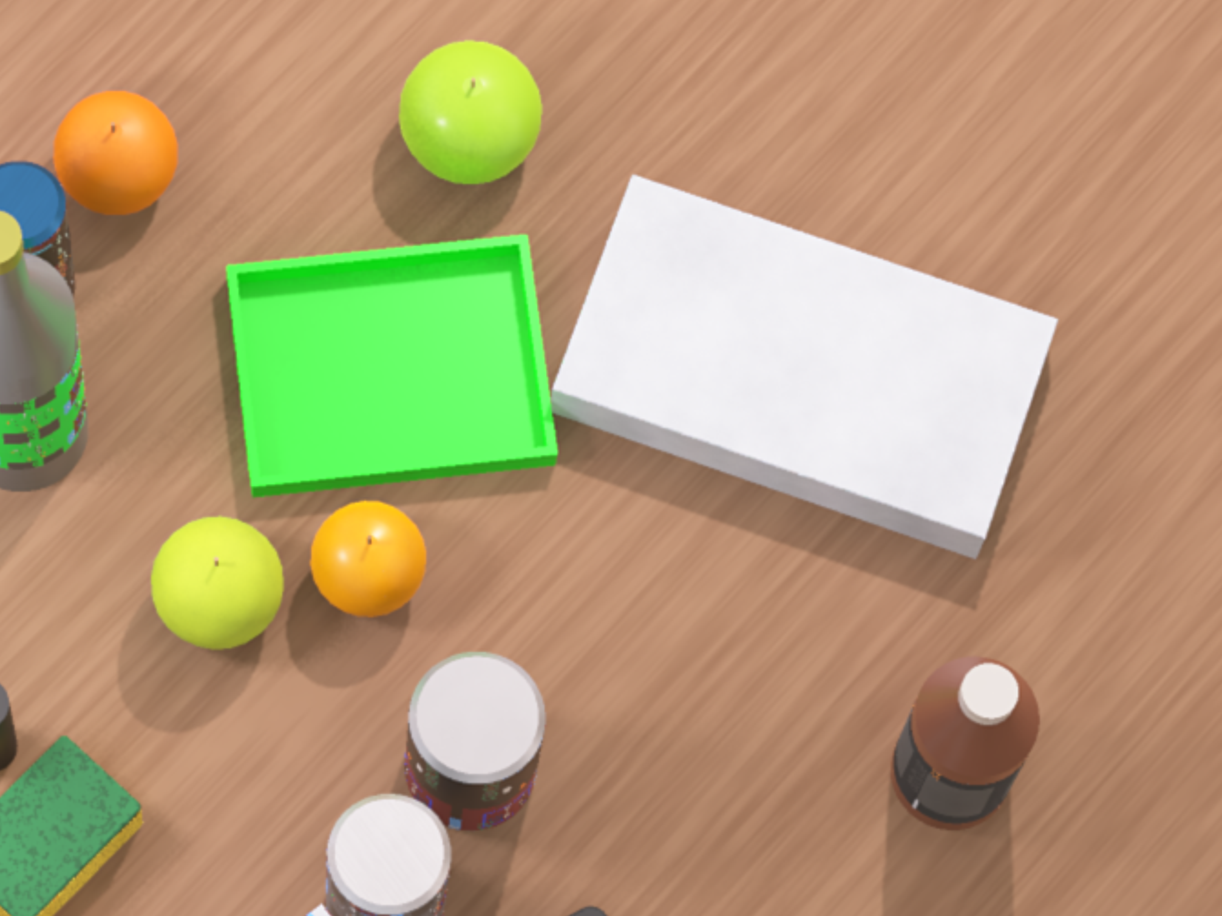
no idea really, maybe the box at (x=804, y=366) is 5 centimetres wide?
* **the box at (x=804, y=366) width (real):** 15 centimetres
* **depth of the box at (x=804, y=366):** 275 centimetres
